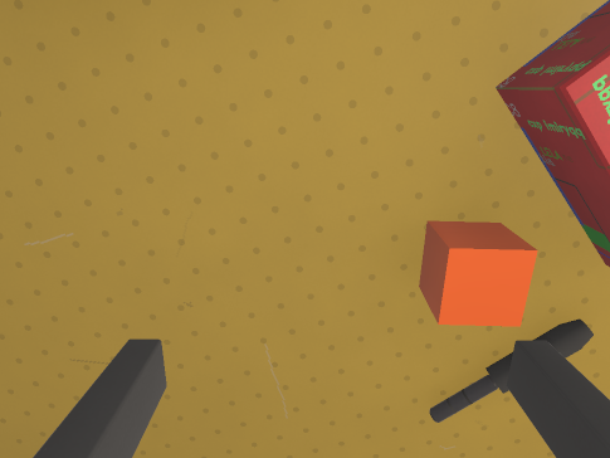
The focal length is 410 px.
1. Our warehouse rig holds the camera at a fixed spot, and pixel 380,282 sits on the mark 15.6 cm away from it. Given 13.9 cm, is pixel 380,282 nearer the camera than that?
no
